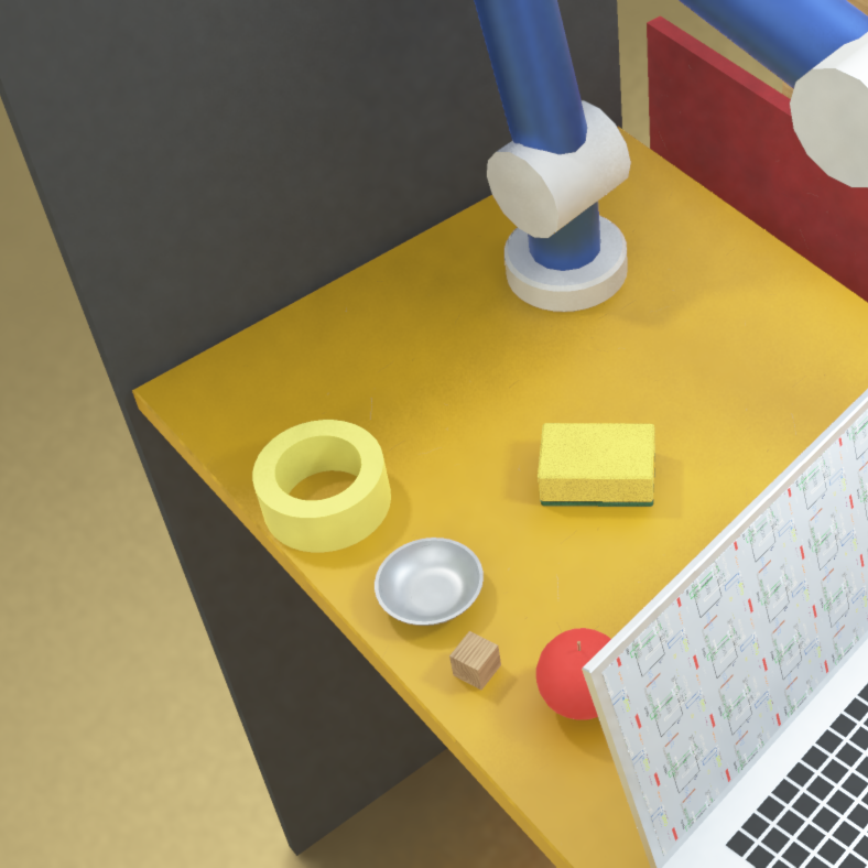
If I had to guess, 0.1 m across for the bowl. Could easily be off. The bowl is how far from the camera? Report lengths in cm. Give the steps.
Physical size ~ 9.1 cm
Edge pixels: (375, 581), (481, 581)
Apparent size = 481 - 375 = 106 px
Focal length ~ 1640 px
Distance from the camera = focal length * physical size / apparent size = 1640 * 9.1 / 106 = 140.8 cm
